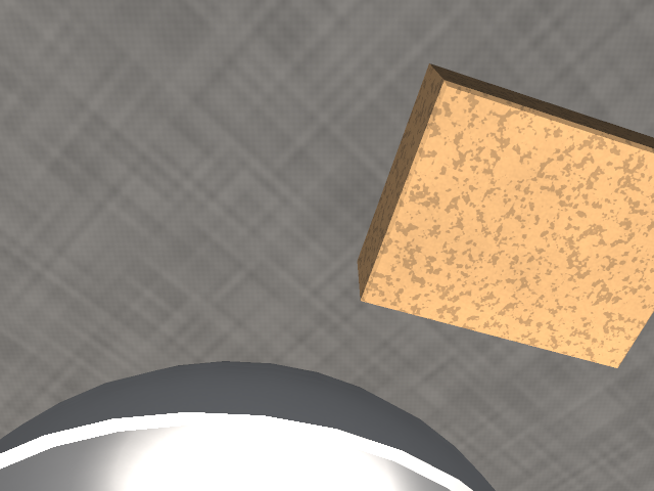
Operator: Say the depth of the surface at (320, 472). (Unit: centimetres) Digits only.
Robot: 18.3
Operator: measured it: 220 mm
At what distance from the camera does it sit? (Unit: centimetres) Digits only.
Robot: 22
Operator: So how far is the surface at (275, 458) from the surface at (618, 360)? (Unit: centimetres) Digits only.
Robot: 12.2
